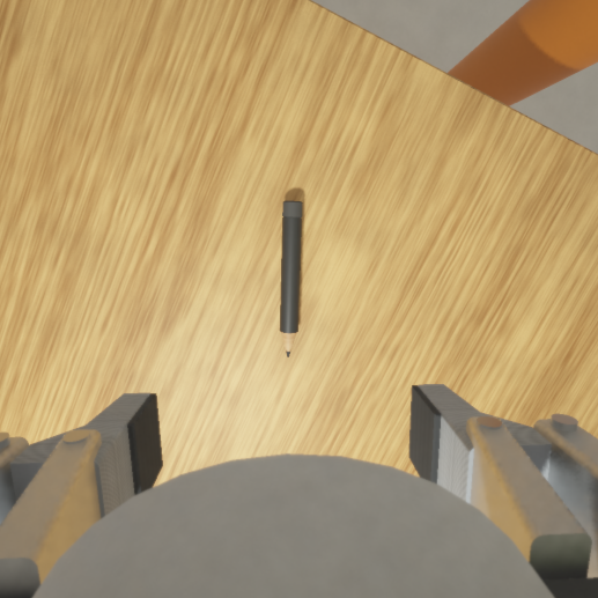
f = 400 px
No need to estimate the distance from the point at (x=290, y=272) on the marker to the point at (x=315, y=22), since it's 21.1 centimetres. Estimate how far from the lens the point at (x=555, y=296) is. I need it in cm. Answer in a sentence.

The point at (x=555, y=296) has a depth from the camera of 39.8 centimetres.

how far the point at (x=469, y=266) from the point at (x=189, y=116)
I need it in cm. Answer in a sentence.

The straight-line distance between the point at (x=469, y=266) and the point at (x=189, y=116) is 29.1 centimetres.

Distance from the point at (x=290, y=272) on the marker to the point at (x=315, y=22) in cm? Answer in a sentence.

Measured point to point, the point at (x=290, y=272) on the marker and the point at (x=315, y=22) are 21.1 centimetres apart.

